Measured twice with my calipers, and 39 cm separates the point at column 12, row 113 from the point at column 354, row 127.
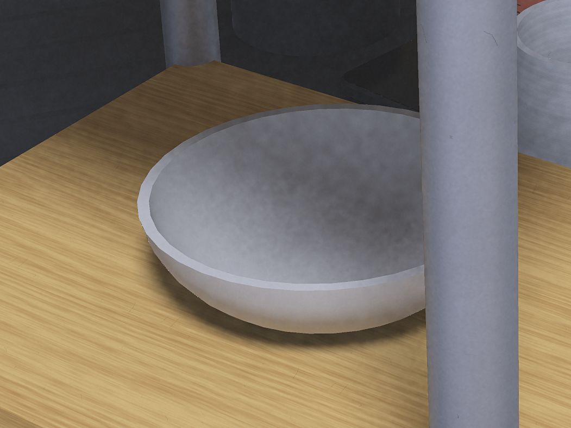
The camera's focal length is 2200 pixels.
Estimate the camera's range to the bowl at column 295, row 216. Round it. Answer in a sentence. It's 46 cm away.
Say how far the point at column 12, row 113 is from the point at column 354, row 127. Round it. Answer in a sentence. The stated value is 39 cm.
